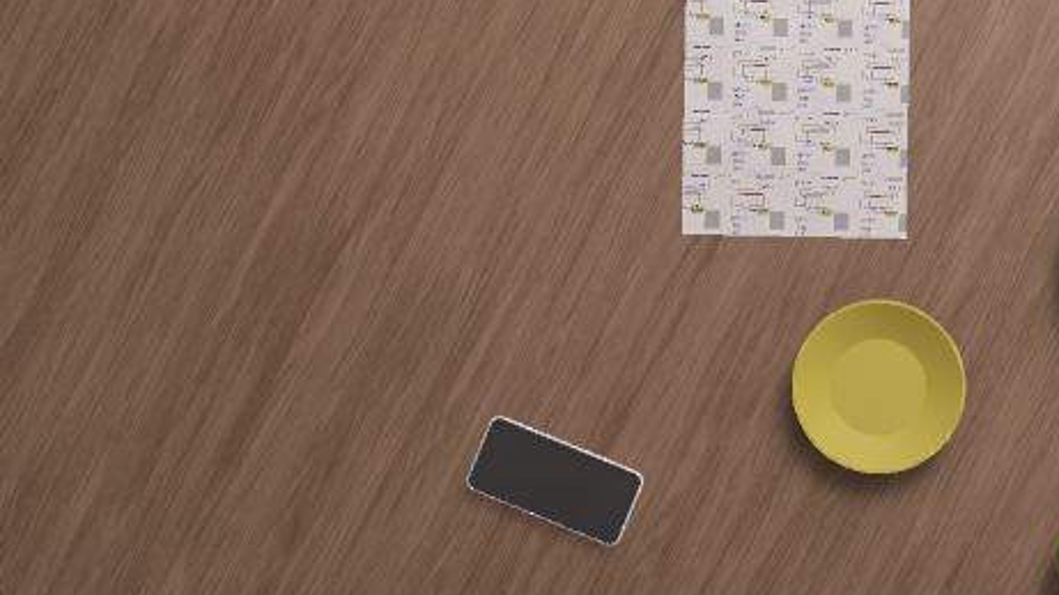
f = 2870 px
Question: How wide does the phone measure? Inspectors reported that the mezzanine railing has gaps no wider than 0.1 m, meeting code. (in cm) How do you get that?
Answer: Depth ≈ 267.4 cm
Edge pixels: (540, 516), (570, 443)
Apparent size = √((570 - 540)² + (516 - 443)²) = 79 px
True size = depth × apparent size / focal length = 267.4 × 79 / 2870 = 7.4 cm
